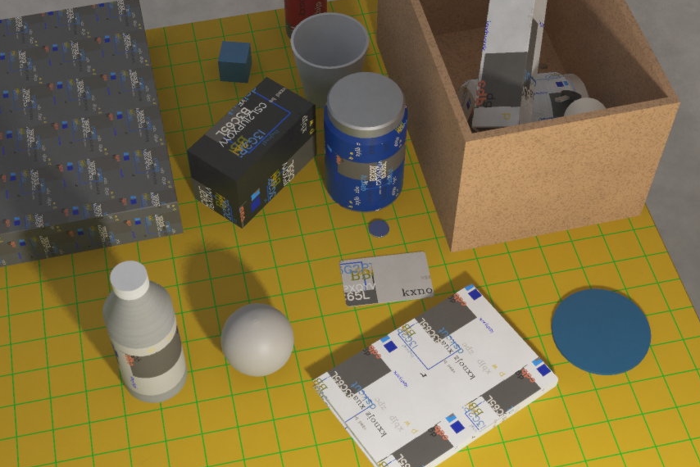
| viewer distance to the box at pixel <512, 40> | 109.2 cm |
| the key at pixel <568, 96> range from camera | 112.6 cm |
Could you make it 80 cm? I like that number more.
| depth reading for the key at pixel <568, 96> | 112.6 cm |
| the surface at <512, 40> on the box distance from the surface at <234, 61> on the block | 32.5 cm |
